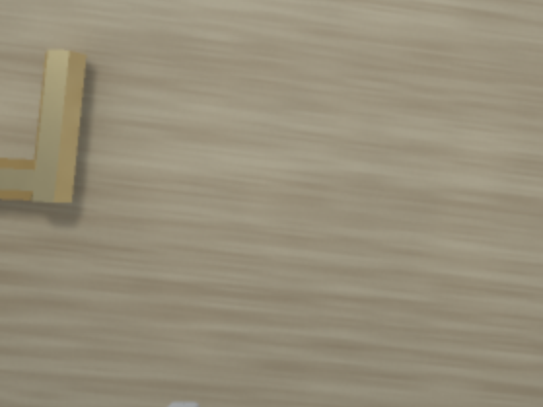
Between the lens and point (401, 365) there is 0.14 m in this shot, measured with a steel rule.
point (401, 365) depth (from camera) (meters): 0.14
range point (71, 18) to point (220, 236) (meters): 0.057
